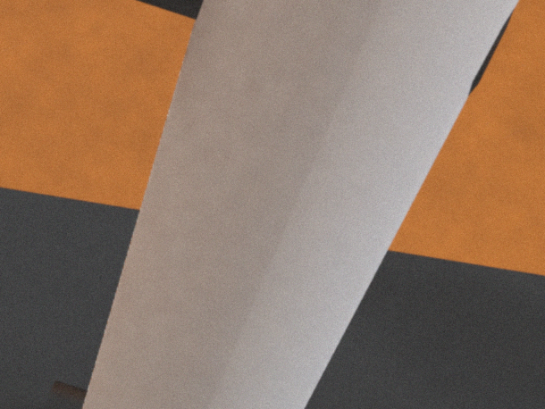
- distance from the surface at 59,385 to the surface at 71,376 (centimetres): 13
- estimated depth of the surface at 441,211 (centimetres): 206
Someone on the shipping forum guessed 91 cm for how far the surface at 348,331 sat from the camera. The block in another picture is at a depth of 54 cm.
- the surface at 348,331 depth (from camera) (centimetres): 94
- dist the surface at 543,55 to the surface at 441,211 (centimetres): 26
